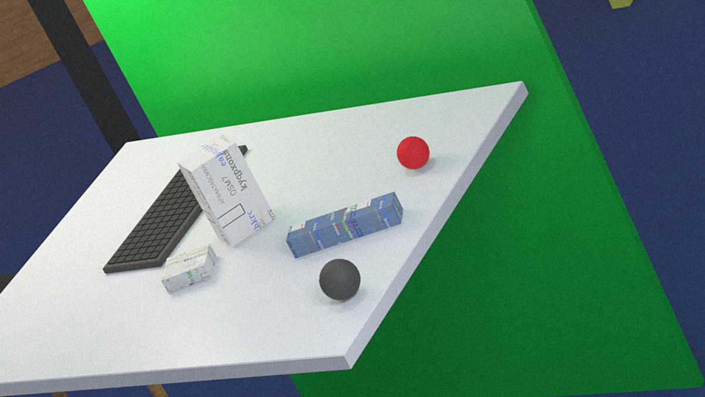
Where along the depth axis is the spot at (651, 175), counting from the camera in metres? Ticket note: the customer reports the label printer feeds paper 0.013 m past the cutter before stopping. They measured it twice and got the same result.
5.33 m
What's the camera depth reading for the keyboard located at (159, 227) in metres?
4.26 m
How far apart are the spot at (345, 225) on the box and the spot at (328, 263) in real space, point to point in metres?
0.18 m
